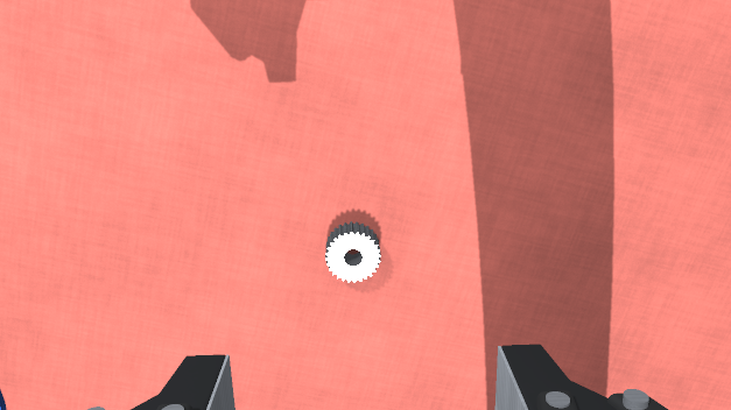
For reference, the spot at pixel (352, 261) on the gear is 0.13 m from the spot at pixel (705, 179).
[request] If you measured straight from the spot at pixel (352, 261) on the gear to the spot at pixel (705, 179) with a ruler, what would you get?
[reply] 0.13 m
